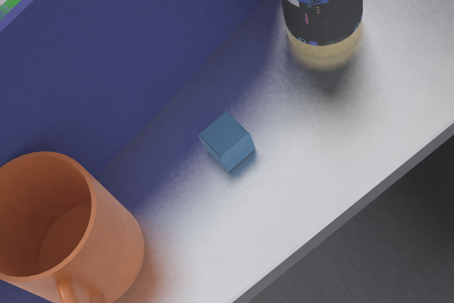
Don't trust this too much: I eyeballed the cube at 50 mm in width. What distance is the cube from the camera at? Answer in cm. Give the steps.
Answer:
Physical size ≈ 3.1 cm
Edge pixels: (211, 155), (243, 127)
Size in pixels = √((243 - 211)² + (155 - 127)²) = 43 px
Focal length ≈ 630 px
Distance from the camera = focal length · physical size / size in pixels = 630 · 3.1 / 43 = 45.4 cm
